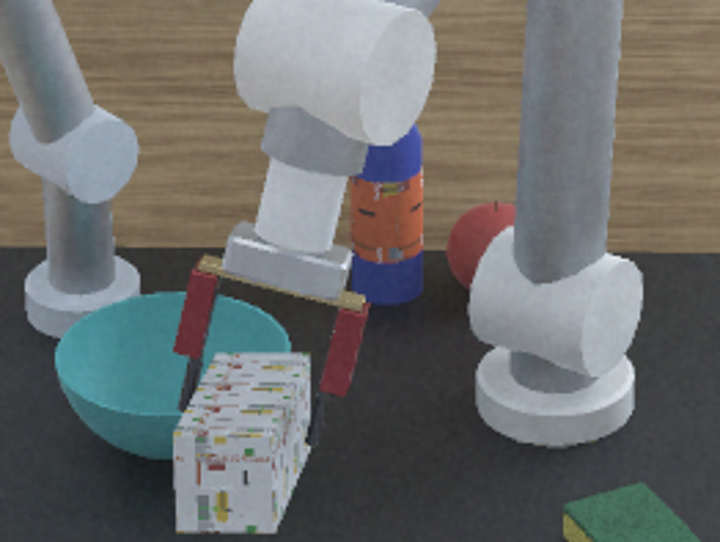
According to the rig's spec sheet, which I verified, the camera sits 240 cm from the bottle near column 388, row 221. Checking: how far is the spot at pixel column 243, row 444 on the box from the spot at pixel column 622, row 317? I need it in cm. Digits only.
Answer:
39
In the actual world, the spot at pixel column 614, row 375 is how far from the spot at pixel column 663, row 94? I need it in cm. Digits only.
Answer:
36
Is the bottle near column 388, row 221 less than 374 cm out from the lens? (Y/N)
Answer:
Y.
